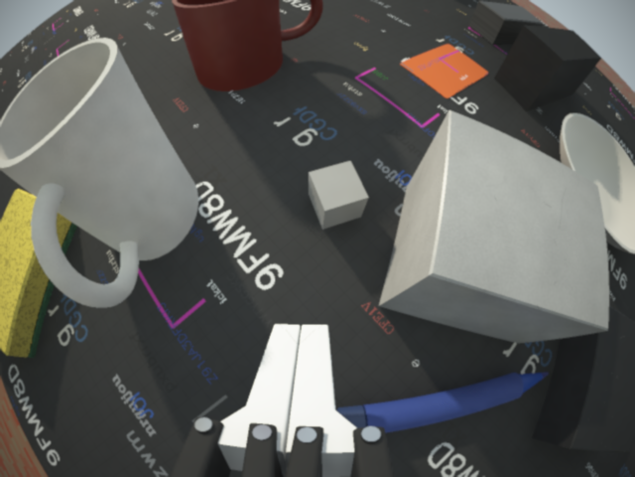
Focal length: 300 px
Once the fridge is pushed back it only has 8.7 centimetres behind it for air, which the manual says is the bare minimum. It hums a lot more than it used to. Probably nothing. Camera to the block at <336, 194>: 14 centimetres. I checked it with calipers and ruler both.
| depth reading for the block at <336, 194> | 14 centimetres. |
